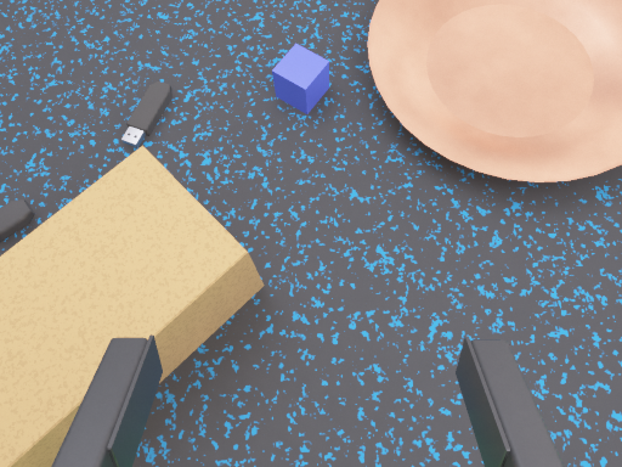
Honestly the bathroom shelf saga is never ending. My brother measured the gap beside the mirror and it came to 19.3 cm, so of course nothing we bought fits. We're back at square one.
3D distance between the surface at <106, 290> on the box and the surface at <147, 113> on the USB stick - 15.5 cm
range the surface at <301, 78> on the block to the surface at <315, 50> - 5.7 cm
